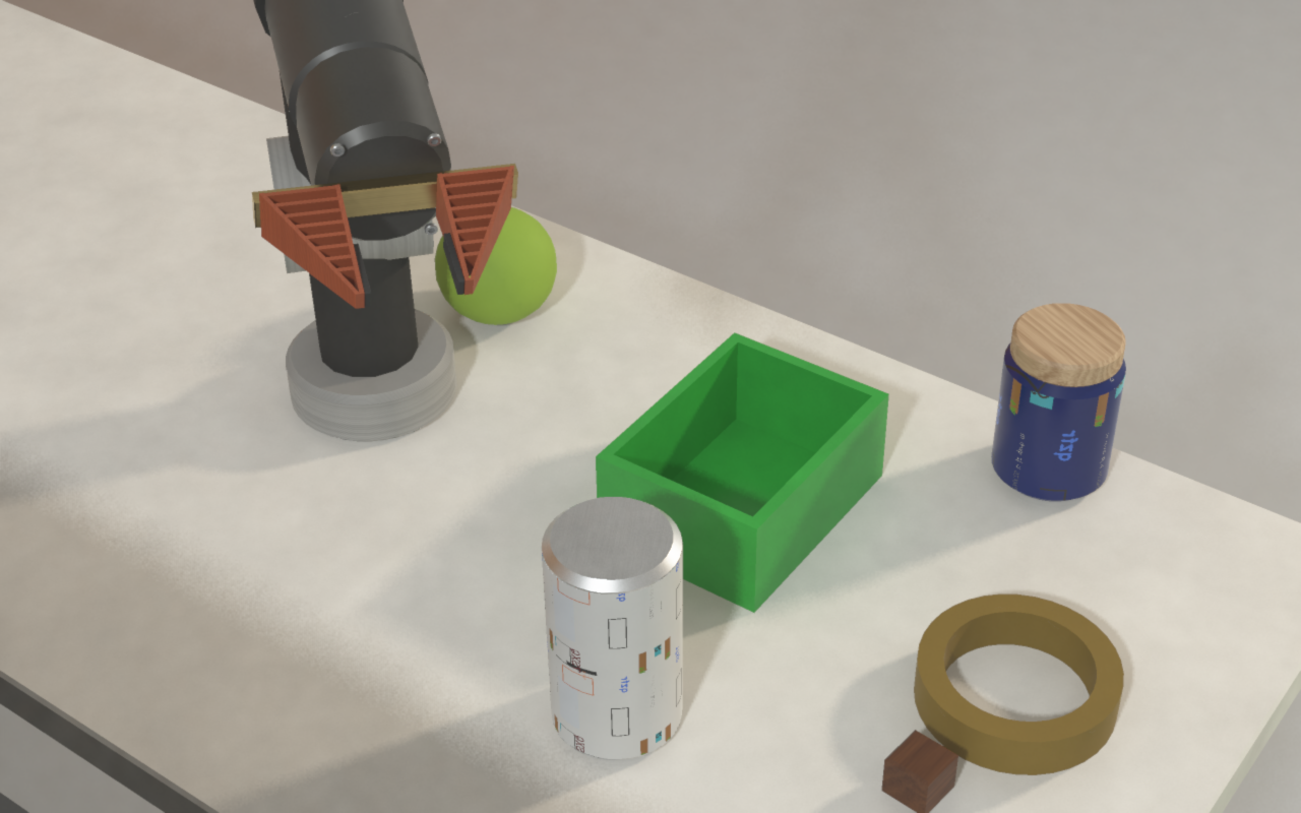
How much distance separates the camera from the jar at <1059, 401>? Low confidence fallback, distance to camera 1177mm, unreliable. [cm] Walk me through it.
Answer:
Real size ≈ 6.6 cm
Endpoints: (999, 392), (1118, 412)
Apparent size = √((1118 − 999)² + (412 − 392)²) = 121 px
Focal length ≈ 1950 px
Distance = focal length × real size ÷ apparent size = 1950 × 6.6 ÷ 121 = 106.4 cm
